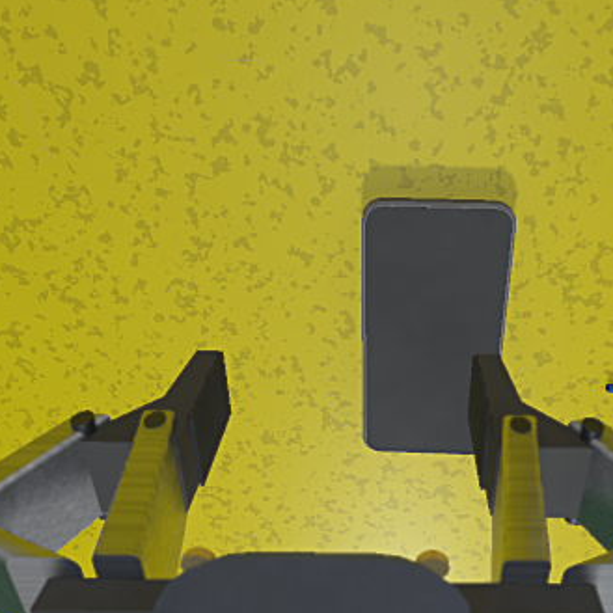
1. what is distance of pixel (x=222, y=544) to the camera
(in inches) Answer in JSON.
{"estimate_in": 14.9}
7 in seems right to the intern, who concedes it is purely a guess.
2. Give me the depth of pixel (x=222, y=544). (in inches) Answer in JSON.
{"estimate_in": 14.9}
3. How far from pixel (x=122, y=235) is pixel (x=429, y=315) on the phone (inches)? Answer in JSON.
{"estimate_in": 6}
